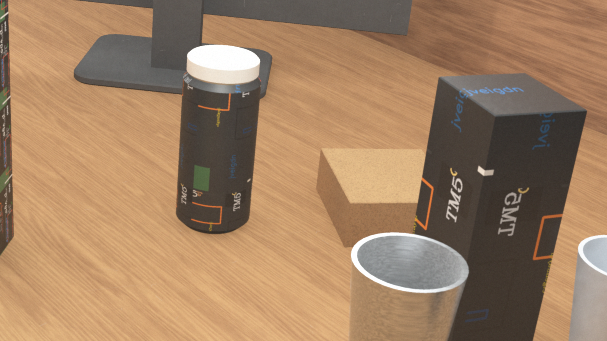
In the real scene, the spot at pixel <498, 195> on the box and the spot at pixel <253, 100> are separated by 24.1 centimeters, point to point.
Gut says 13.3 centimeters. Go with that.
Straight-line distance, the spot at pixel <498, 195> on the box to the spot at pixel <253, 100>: 24.1 centimeters.
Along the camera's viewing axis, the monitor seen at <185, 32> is 112.7 centimeters out.
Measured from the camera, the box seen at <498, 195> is 61 centimeters away.
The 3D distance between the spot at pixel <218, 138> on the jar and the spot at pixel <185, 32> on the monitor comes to 38.5 centimeters.
